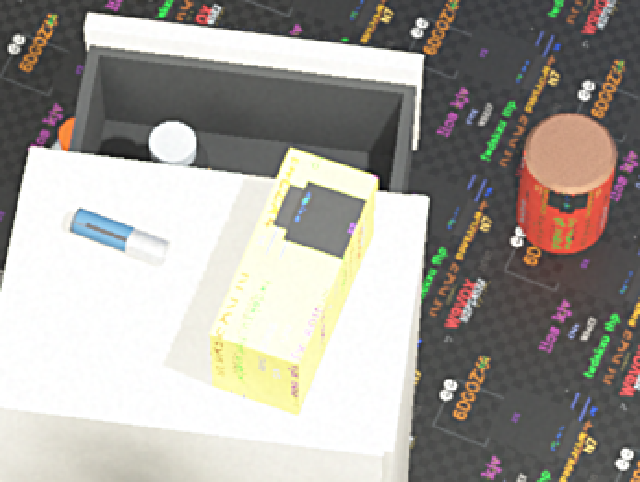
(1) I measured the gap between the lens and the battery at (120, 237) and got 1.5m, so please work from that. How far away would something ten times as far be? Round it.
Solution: 15m.
